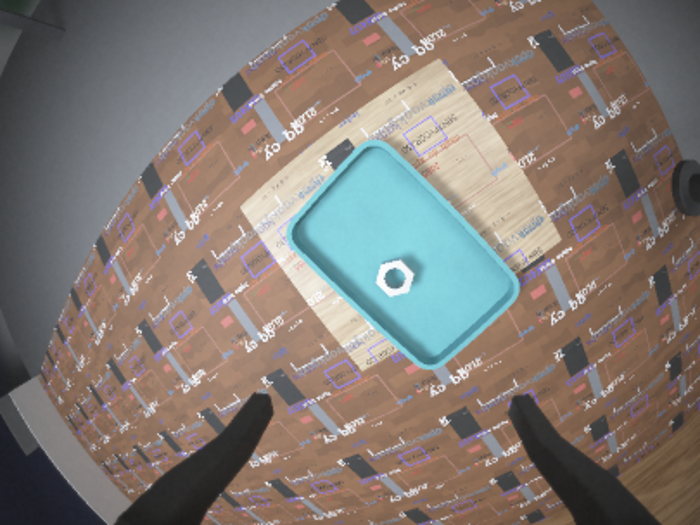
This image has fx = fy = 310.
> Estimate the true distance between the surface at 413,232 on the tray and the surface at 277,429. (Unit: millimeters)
About 385 mm.
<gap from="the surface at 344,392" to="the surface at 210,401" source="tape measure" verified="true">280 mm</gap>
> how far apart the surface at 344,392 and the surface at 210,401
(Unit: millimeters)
280 mm.
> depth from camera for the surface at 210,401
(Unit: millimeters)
About 518 mm.
